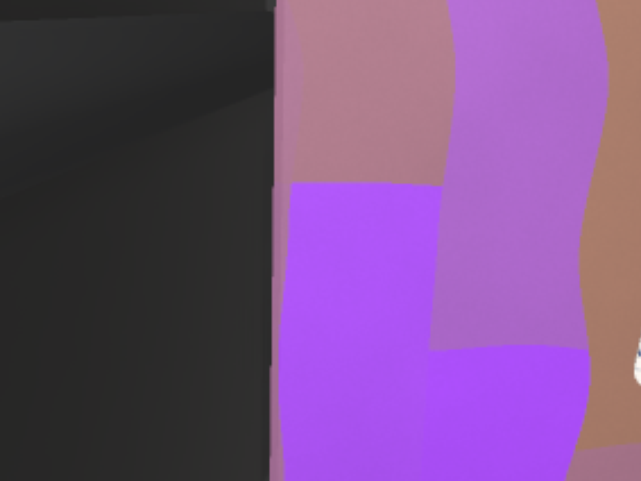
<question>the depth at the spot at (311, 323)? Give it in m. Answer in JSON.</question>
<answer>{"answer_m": 0.157}</answer>
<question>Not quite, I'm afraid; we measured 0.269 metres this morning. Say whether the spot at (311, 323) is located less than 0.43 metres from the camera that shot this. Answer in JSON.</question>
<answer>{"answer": true}</answer>
